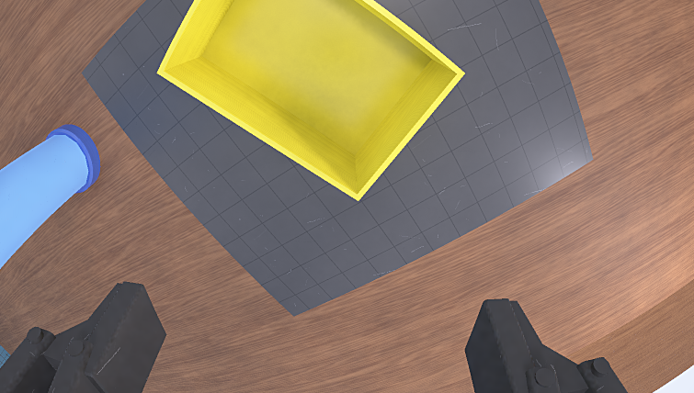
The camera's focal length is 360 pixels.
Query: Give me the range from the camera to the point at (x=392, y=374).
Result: 23.1 inches.
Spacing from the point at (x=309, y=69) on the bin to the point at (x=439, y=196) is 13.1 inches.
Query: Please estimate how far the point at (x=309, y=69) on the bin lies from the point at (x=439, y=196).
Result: 13.1 inches.
